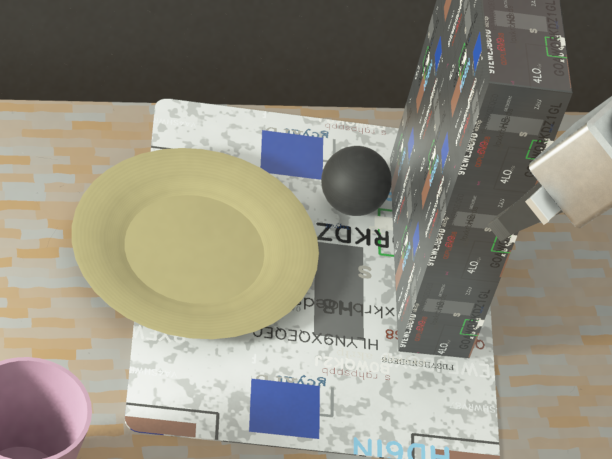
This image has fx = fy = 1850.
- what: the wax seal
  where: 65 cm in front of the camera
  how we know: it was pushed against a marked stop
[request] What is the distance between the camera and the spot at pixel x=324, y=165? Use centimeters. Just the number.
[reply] 154
